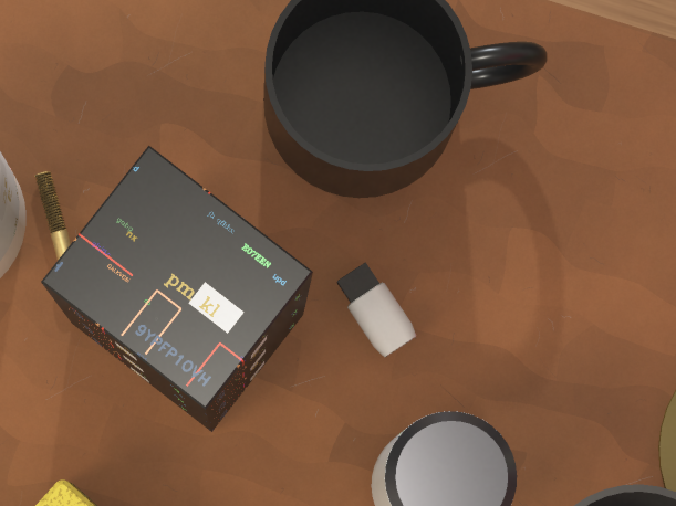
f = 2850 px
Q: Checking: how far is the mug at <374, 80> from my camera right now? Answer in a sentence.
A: I'd estimate 1.287 m.
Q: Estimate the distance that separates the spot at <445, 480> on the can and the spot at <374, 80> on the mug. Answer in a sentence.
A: I'd say 0.226 m.
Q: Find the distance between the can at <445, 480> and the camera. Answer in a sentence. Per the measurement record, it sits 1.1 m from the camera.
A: That's 1.1 m.
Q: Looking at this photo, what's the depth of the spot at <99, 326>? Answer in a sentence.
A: The camera is 1.044 m from the spot at <99, 326>.
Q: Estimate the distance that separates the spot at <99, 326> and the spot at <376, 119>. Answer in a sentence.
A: I get 0.239 m.
